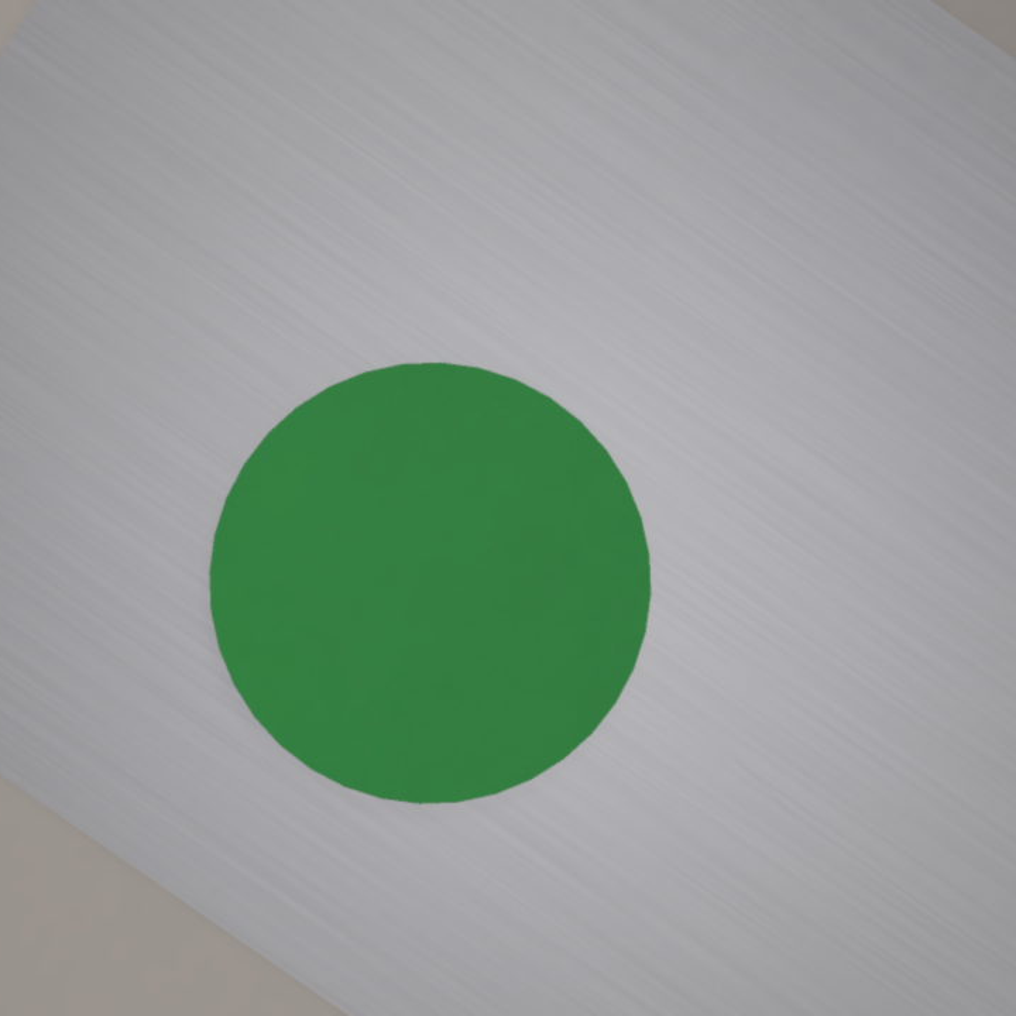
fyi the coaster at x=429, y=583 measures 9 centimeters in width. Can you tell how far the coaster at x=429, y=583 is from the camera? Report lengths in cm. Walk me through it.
Actual span = 9.0 cm (as stated)
Edge pixels: (256, 447), (603, 718)
Apparent span = √((603 - 256)² + (718 - 447)²) = 440 px
Focal length ≈ 3210 px
Distance from the camera = focal length × actual span / apparent span = 3210 × 9.0 / 440 = 65.7 cm
